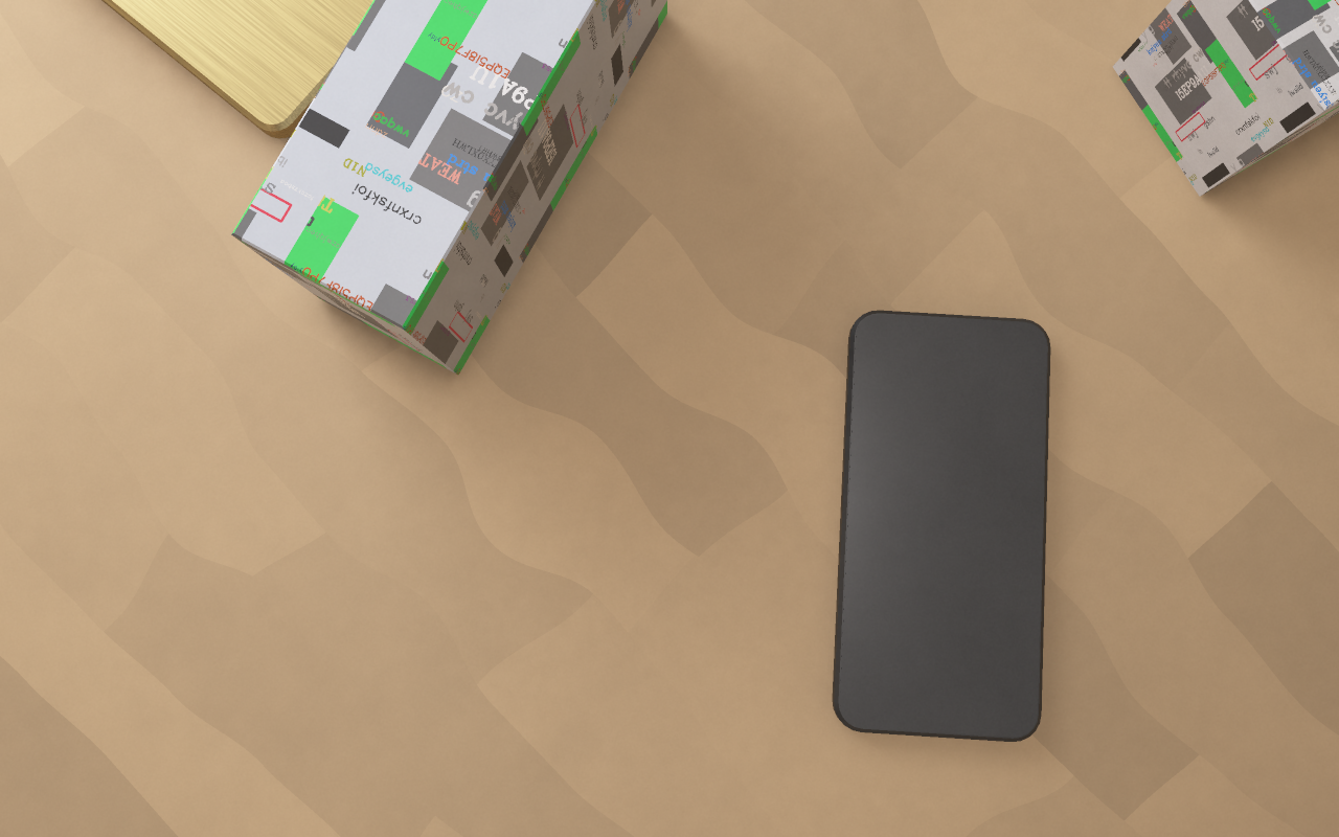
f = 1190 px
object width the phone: 8 centimetres.
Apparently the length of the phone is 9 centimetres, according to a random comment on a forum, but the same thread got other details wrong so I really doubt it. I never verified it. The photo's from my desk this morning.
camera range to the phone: 45 centimetres.
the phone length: 16 centimetres.
